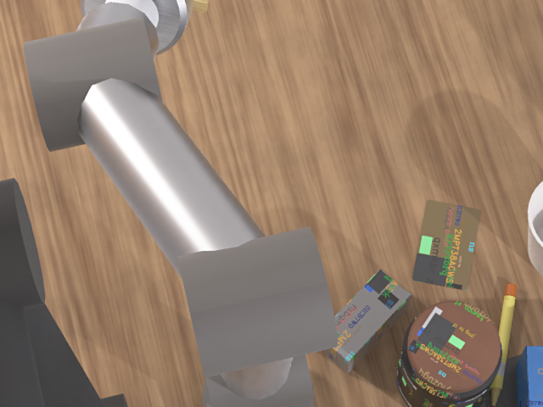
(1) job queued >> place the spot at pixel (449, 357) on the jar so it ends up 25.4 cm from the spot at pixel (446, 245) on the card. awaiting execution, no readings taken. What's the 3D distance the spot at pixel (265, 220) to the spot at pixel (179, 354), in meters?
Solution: 0.16 meters
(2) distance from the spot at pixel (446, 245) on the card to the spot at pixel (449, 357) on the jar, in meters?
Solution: 0.191 meters
